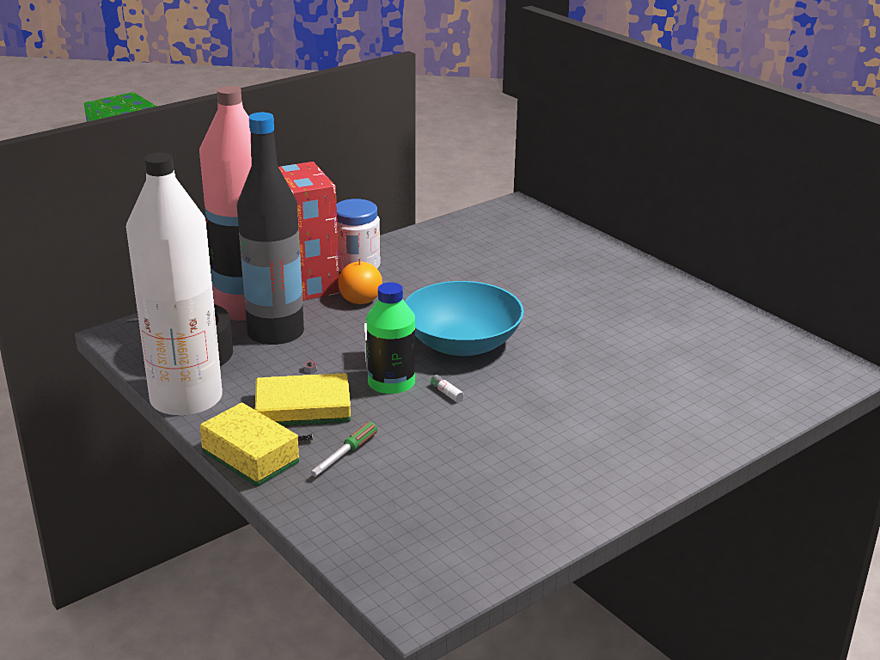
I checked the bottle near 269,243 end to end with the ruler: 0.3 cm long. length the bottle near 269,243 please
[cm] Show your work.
0.3 cm can't be right, so I'll go by the picture.
Distance from the camera ≈ 149.9 cm
Edge pixels: (260, 112), (276, 344)
Apparent span = √((276 - 260)² + (344 - 112)²) = 233 px
Focal length ≈ 1190 px
True span = distance from the camera × apparent span / focal length = 149.9 × 233 / 1190 = 29.4 cm
